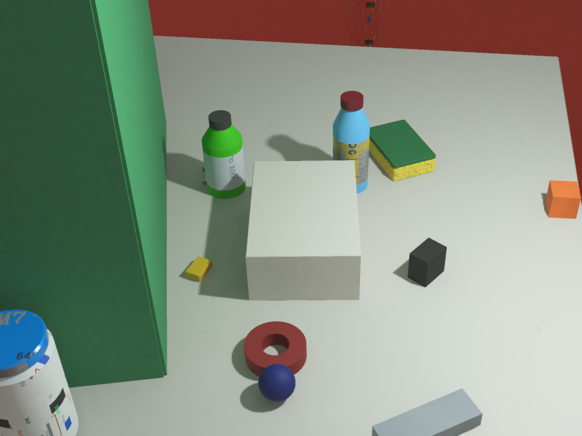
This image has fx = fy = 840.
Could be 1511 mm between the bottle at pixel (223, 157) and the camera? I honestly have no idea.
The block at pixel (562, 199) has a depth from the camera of 1097 mm.
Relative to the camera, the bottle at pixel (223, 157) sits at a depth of 1125 mm.
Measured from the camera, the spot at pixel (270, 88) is 1395 mm away.
